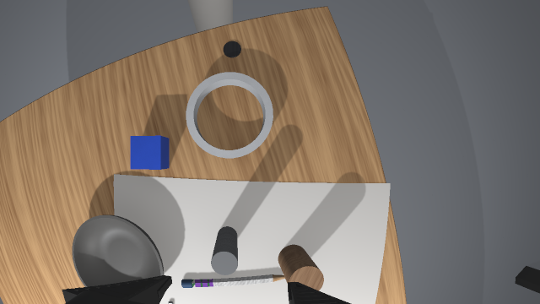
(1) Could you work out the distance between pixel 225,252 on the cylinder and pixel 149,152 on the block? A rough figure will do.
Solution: ~13 cm
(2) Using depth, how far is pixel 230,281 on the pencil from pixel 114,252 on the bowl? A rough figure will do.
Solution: ~15 cm
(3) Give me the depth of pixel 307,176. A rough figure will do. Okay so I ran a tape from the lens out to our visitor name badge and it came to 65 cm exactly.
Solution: ~30 cm
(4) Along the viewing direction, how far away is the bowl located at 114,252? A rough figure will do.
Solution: ~27 cm
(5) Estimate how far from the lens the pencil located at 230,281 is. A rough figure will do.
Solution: ~28 cm
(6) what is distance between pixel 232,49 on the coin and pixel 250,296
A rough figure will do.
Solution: ~30 cm
